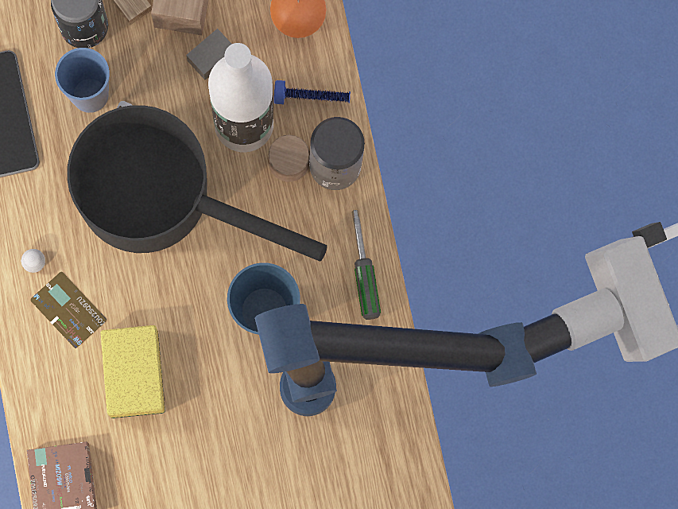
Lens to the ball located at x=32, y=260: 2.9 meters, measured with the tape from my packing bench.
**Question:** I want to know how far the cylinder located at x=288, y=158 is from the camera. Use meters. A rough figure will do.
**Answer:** ~2.9 meters.

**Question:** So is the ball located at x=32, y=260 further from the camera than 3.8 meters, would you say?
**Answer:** No.

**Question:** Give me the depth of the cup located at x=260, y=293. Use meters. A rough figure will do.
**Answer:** ~2.9 meters.

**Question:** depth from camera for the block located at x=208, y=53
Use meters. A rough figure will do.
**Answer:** ~3 meters.

